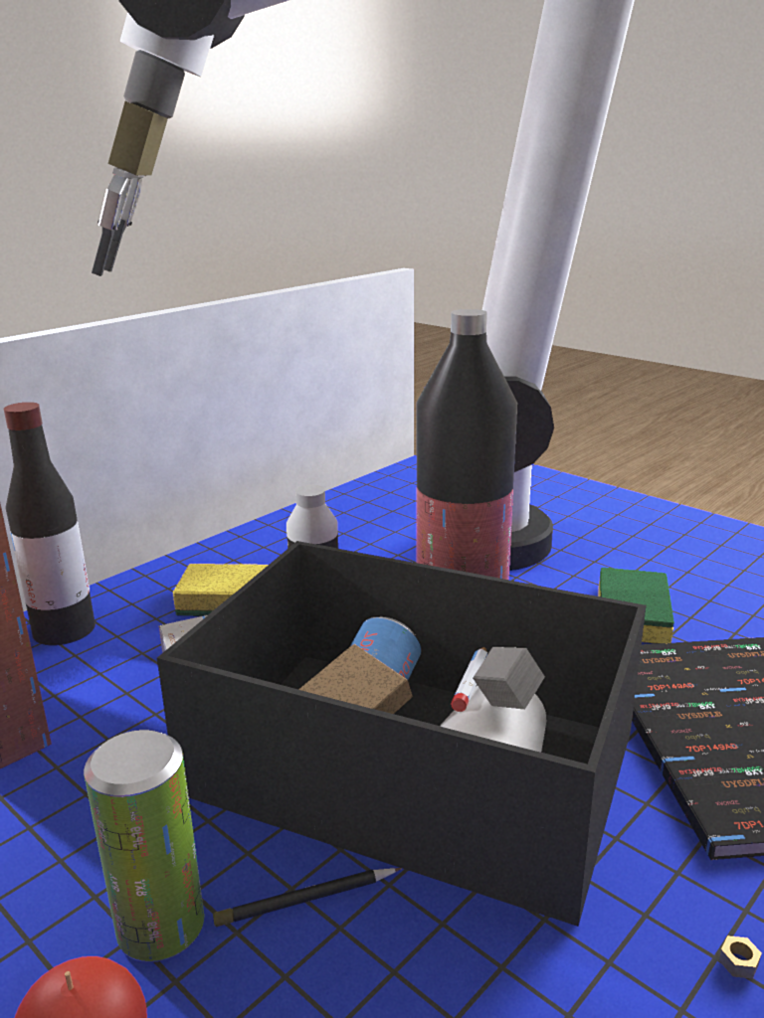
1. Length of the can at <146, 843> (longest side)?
13.8 centimetres.
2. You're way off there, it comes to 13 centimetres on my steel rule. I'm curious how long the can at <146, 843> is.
13 centimetres.
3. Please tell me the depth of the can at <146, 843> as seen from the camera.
43.9 centimetres.
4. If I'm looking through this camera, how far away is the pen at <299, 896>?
50.8 centimetres.
